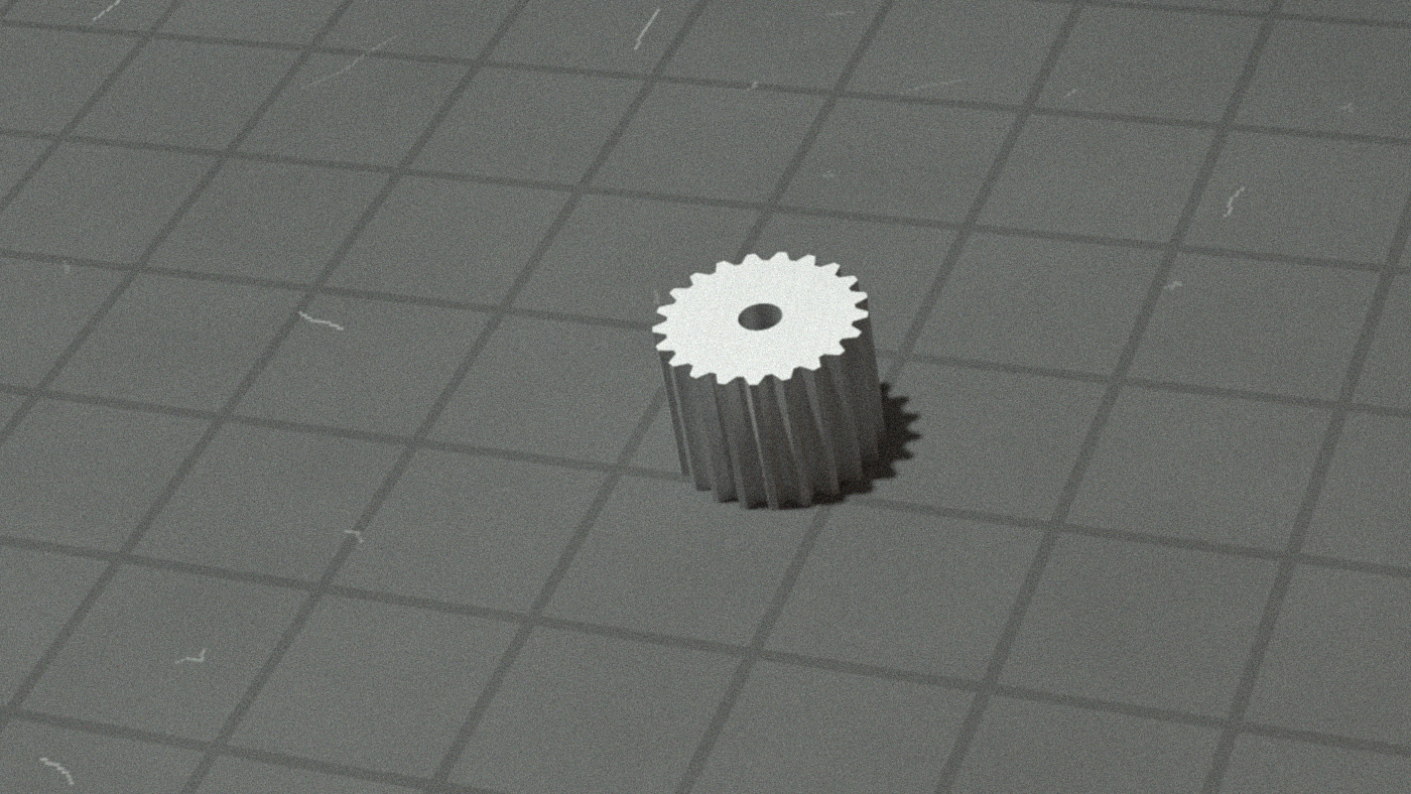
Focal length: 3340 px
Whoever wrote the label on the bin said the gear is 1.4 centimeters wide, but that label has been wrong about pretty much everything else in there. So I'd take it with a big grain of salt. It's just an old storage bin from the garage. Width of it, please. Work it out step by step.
Distance from the camera ≈ 44.2 cm
Edges: (665, 397), (876, 364)
Size in the image = sqrt((876 - 665)^2 + (397 - 364)^2) = 214 px
True size = distance from the camera * size in the image / focal length = 44.2 * 214 / 3340 = 2.8 cm
